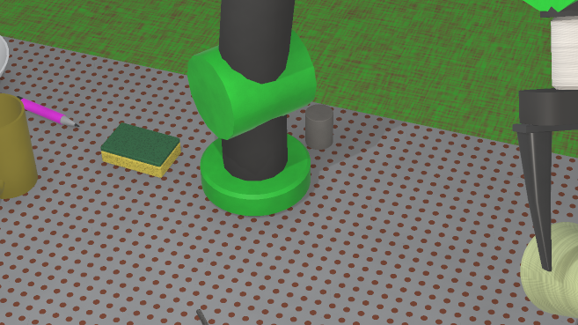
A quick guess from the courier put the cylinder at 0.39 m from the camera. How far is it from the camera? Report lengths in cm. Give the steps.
True size ~ 3.5 cm
Opposite edges: (305, 126), (332, 126)
Apparent size = 332 - 305 = 27 px
Focal length ~ 1250 px
Depth = focal length * true size / apparent size = 1250 * 3.5 / 27 = 162.0 cm
